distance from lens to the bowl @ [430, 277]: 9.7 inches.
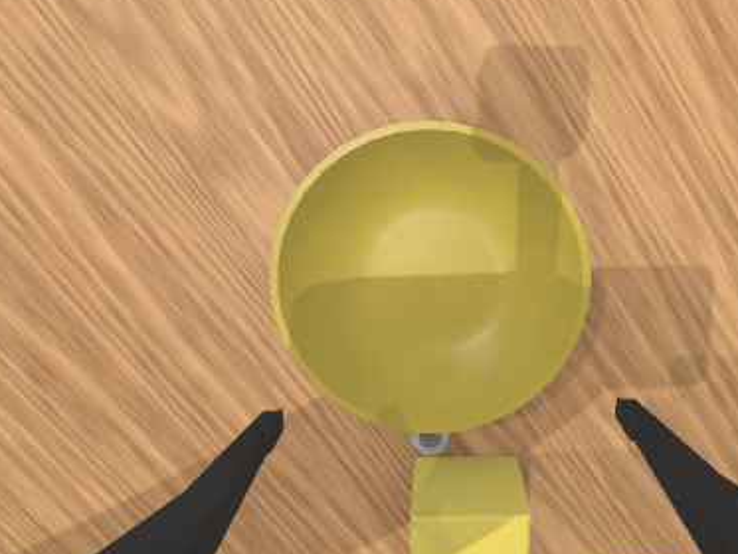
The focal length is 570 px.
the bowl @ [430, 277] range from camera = 9.7 inches
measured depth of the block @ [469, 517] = 8.7 inches
